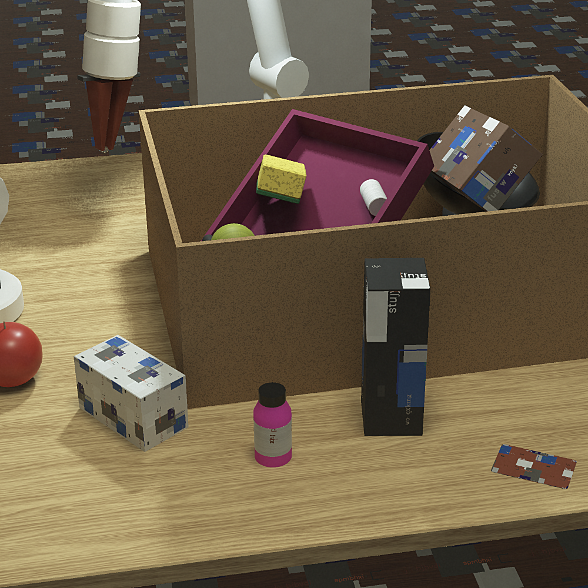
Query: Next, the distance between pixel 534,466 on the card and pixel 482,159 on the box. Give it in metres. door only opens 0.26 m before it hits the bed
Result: The distance is about 0.38 m.
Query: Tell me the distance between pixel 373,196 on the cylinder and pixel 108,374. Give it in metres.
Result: Just about 0.41 m.
